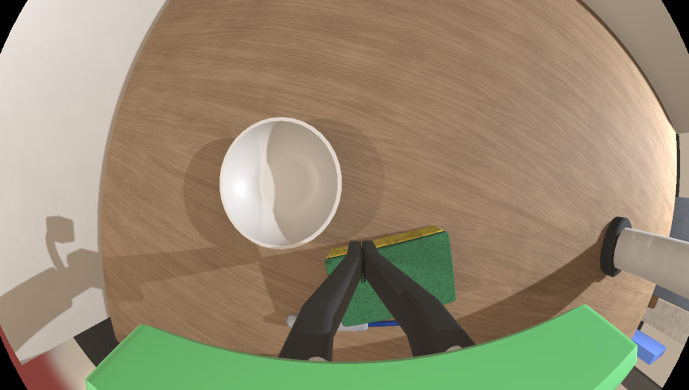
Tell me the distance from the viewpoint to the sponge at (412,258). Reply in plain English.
The camera is 164 millimetres from the sponge at (412,258).
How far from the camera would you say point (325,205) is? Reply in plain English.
Point (325,205) sits about 184 millimetres away.
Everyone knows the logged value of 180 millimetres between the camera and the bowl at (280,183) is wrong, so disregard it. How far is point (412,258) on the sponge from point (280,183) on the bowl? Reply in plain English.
I'd say 126 millimetres.
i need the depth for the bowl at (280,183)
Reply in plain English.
Looks like 197 millimetres.
